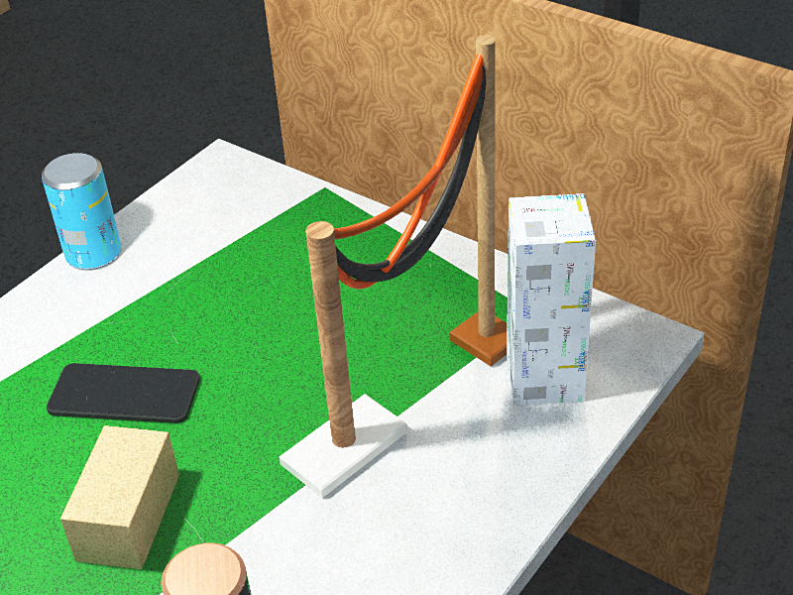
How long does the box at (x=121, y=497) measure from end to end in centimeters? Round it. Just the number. 13
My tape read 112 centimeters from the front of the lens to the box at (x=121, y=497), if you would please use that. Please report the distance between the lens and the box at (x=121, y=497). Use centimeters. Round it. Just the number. 112
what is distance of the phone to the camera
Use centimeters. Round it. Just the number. 129
